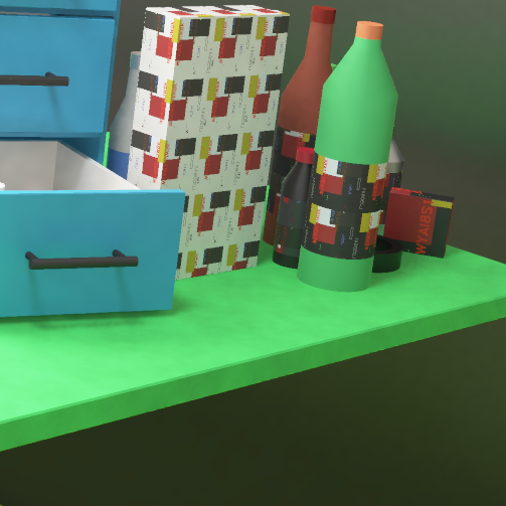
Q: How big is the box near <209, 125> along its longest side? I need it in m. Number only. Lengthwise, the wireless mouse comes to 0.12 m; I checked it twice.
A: 0.31
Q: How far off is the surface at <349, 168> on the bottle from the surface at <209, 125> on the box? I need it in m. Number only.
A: 0.17
